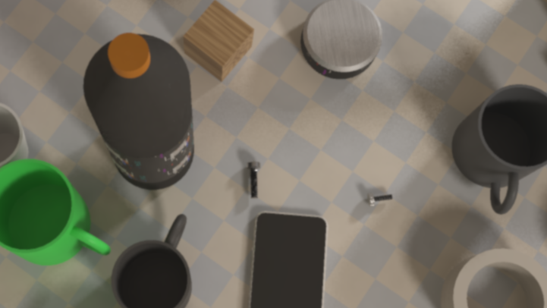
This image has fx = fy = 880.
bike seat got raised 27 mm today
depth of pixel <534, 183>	962 mm
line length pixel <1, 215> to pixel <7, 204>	17 mm
